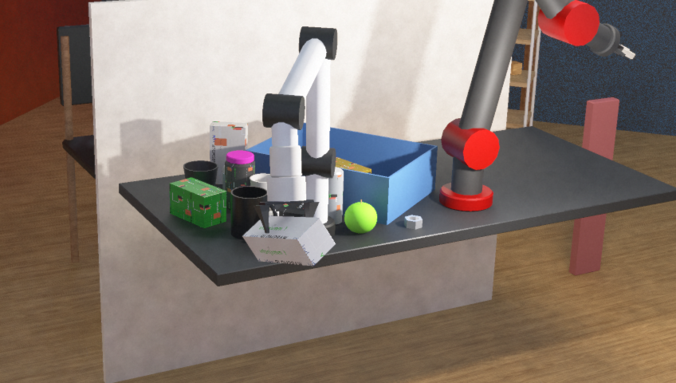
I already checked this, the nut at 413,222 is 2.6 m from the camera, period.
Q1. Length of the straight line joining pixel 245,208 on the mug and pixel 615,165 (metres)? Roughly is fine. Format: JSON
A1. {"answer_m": 1.1}

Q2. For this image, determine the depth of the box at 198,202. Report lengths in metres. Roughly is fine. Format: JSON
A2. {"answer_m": 2.6}

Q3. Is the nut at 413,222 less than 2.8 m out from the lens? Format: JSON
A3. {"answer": true}

